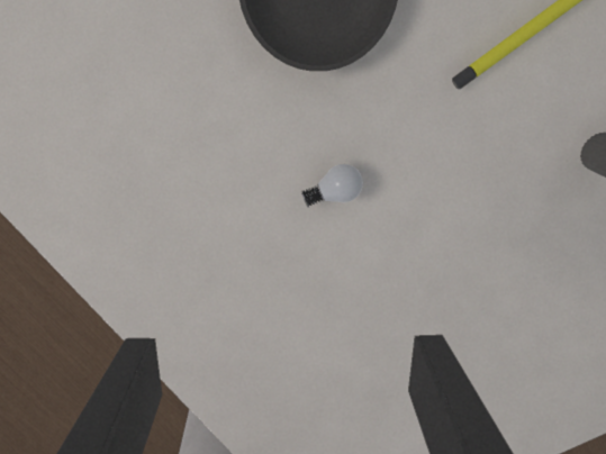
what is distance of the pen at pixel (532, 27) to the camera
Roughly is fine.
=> 0.28 m
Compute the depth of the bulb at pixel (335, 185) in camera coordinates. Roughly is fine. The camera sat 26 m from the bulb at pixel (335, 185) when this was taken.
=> About 0.3 m, going by the photo. Is 26 m a typo?
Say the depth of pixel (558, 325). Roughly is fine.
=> 0.37 m
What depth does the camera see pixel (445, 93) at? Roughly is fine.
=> 0.3 m
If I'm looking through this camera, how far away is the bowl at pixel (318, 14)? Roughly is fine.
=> 0.28 m
